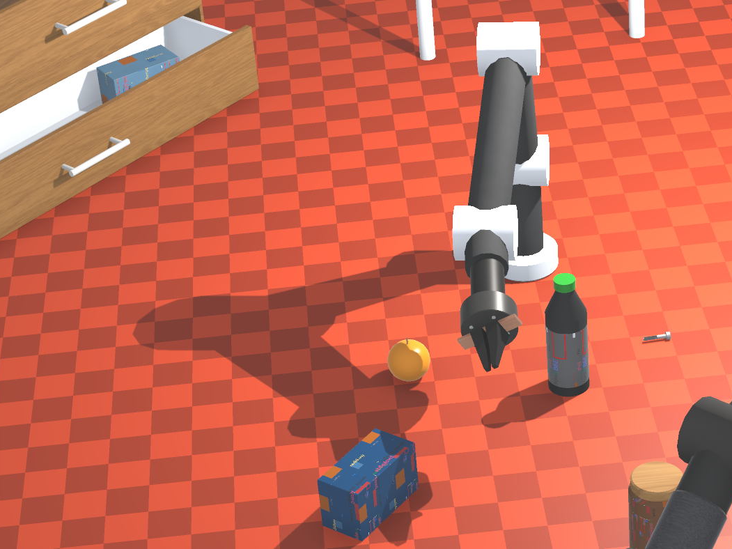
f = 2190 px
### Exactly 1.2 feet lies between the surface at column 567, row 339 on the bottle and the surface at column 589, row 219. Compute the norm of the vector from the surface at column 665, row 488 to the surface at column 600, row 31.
3.7 feet

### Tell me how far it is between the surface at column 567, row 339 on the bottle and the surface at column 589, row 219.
1.2 feet

